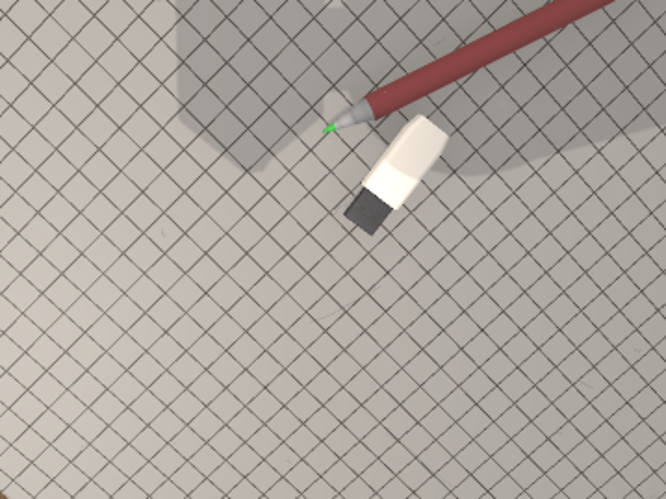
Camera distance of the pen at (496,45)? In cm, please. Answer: 30.9
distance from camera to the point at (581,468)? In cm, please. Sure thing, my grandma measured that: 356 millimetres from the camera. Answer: 35.6
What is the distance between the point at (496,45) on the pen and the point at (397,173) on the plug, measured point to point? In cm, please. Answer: 5.1
